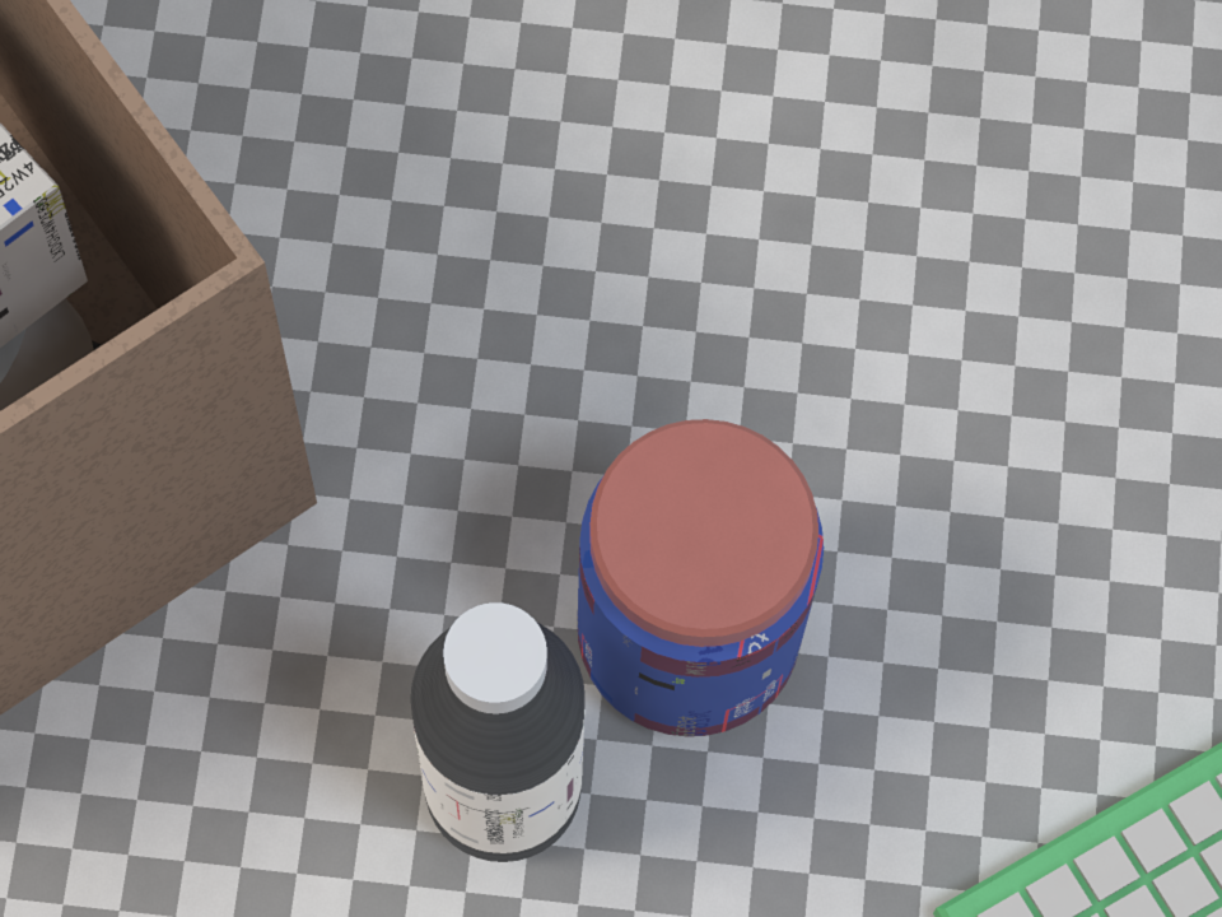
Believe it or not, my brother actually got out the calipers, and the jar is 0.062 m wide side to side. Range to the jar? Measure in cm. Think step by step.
Real span = 6.2 cm (your figure)
Edges: (579, 563), (815, 592)
Apparent span = sqrt((815 - 579)^2 + (592 - 563)^2) = 238 px
Focal length: about 3210 px
Distance from the camera = focal length * real span / apparent span = 3210 * 6.2 / 238 = 83.6 cm
